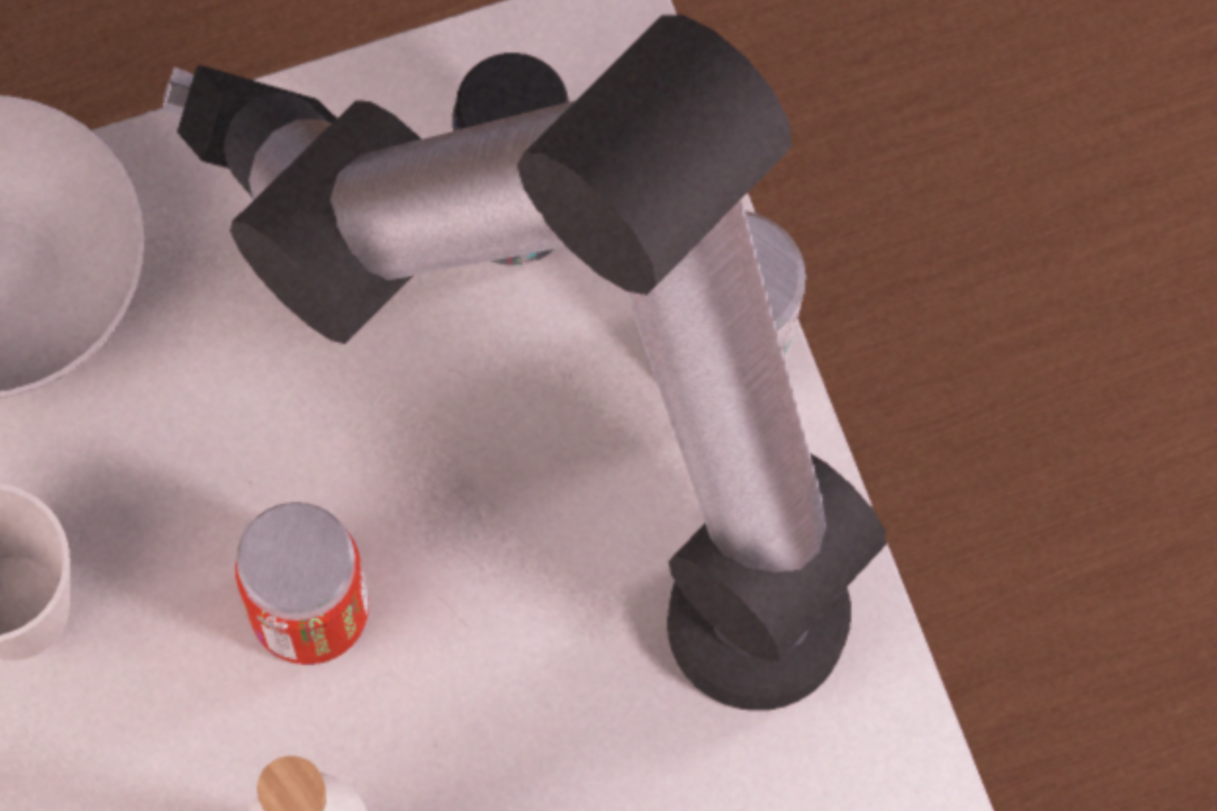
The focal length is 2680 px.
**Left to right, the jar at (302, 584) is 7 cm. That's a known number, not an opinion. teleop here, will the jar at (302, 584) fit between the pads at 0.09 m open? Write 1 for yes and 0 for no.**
1

